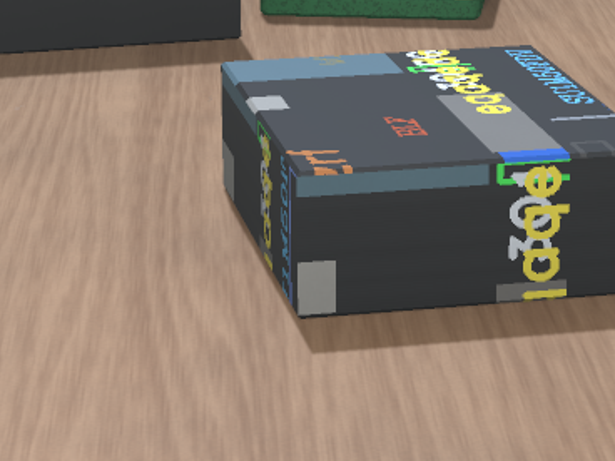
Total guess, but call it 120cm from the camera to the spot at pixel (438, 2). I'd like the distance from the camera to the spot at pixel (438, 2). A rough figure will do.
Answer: 65cm
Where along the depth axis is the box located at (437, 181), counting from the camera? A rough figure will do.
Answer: 42cm
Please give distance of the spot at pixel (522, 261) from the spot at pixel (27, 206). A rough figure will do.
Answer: 12cm
